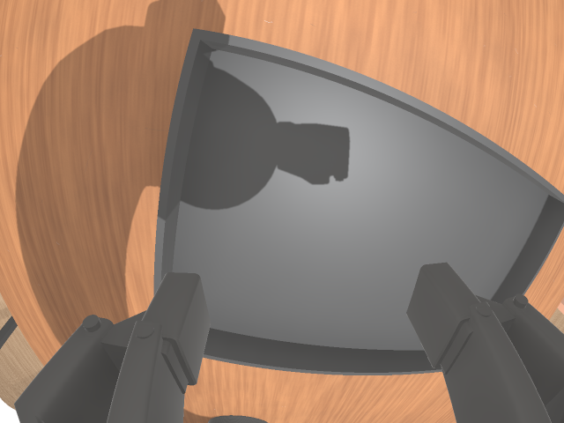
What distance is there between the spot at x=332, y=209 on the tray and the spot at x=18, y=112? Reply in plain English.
About 24 cm.
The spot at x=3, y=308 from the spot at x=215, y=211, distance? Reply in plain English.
About 221.7 cm, straight-line.
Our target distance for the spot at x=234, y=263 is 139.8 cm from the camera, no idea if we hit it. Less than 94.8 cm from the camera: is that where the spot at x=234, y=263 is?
Yes.
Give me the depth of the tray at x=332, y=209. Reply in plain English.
About 16.7 cm from the camera.
